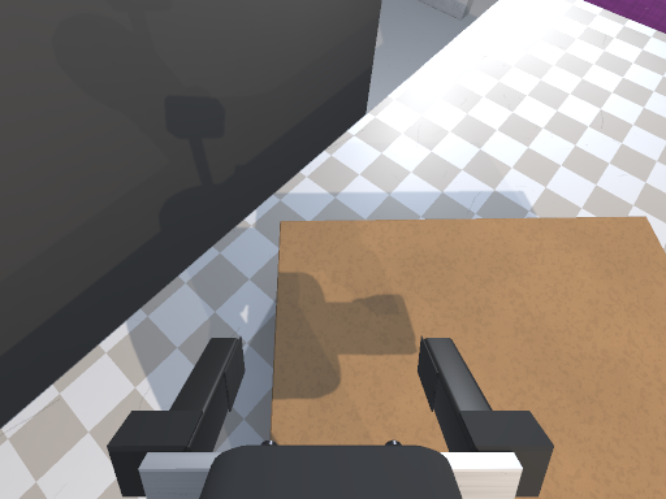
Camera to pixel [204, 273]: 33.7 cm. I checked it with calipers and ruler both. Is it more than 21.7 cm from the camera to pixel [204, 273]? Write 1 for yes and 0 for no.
1
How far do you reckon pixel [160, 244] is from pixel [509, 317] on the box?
around 74.4 cm
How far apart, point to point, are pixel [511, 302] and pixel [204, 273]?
around 27.6 cm
